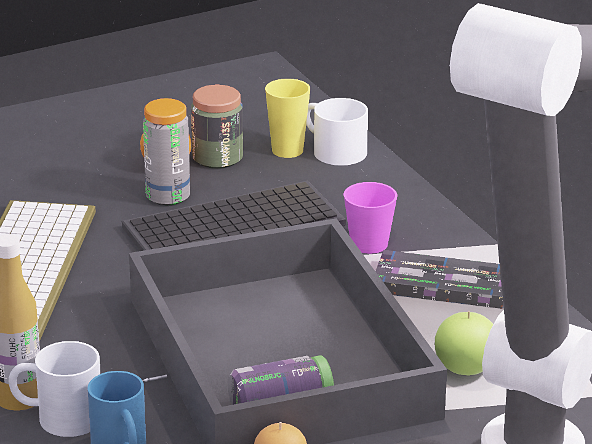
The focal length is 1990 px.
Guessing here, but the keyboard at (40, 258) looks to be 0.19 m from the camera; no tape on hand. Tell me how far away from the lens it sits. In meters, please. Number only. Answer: 2.8
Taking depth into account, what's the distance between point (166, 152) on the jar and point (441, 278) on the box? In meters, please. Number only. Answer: 0.46
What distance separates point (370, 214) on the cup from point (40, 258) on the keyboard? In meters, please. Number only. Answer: 0.47
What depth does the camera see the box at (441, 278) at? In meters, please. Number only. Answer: 2.75
